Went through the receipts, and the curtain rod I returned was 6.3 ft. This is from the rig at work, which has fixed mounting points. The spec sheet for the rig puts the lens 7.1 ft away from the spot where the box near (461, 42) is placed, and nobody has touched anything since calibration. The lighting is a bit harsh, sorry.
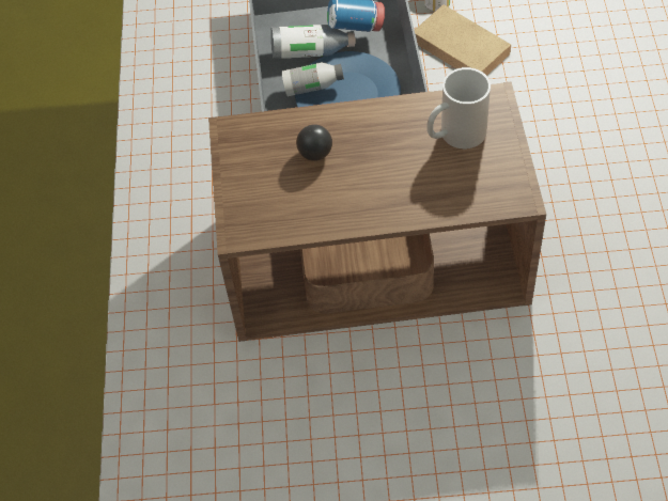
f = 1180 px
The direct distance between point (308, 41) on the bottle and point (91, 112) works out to 3.1 ft.
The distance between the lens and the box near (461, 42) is 7.1 ft.
